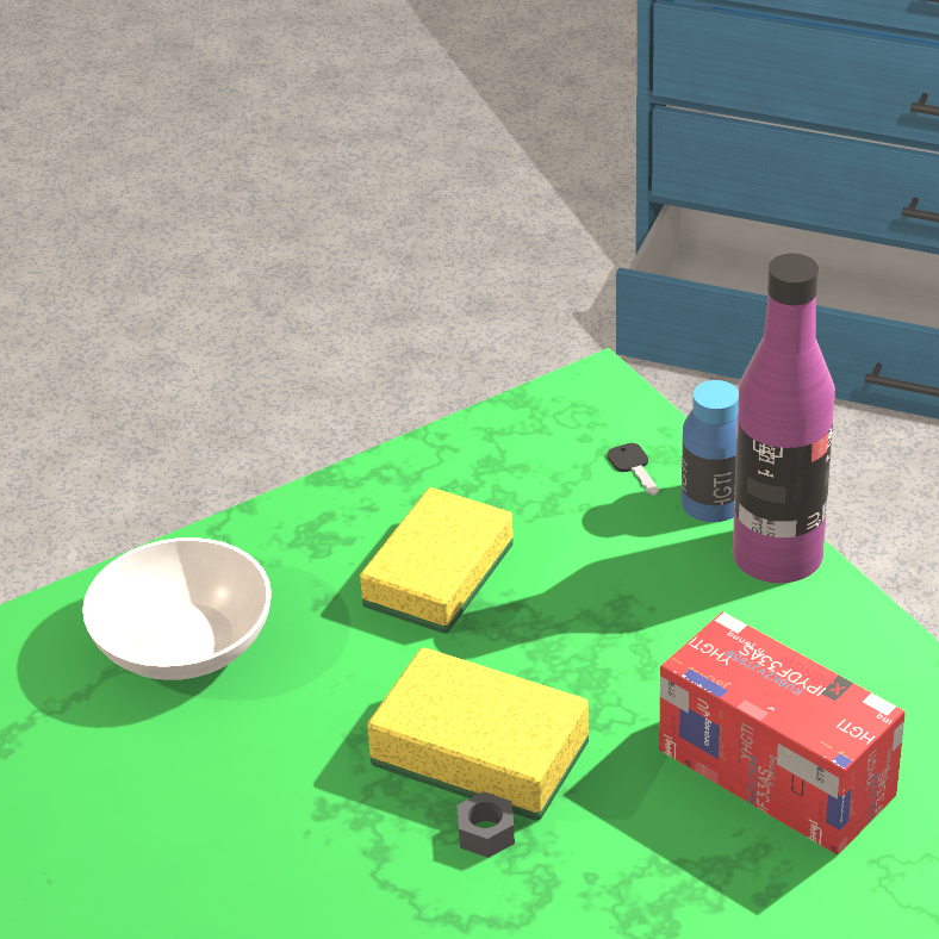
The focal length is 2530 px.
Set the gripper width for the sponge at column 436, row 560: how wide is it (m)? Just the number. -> 0.07
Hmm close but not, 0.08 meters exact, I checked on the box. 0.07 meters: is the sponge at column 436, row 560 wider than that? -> yes
